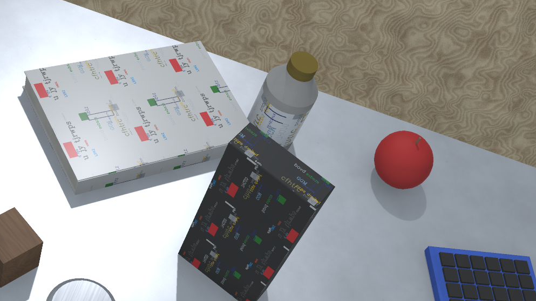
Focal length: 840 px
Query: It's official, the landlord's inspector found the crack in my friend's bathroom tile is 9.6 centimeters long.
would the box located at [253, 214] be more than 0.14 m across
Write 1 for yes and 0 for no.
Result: 0
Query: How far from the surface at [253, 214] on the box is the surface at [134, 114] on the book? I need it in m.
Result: 0.223
